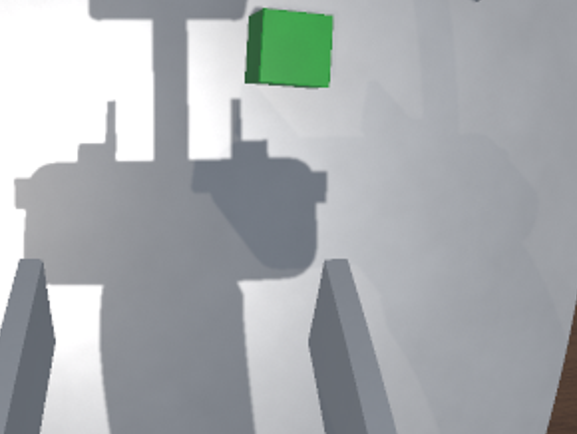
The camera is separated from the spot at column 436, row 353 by 365 mm.
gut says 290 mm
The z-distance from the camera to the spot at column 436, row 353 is 365 mm.
